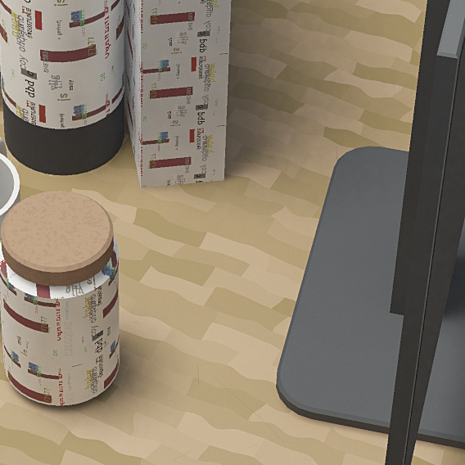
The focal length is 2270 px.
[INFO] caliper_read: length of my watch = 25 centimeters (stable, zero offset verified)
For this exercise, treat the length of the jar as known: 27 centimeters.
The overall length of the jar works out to 27 centimeters.
